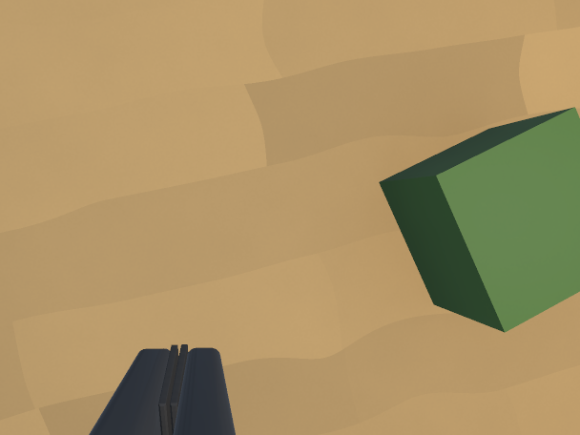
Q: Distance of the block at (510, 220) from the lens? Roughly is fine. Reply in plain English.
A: That's 0.16 meters.
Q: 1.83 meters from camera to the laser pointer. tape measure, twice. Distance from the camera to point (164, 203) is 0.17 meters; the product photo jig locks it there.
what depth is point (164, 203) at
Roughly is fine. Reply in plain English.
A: The stated value is 0.17 meters.
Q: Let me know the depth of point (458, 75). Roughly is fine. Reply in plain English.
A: 0.19 meters from the camera.
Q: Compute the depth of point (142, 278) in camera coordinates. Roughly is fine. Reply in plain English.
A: It's 0.17 meters away.
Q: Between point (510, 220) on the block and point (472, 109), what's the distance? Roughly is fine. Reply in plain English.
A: I get 0.05 meters.
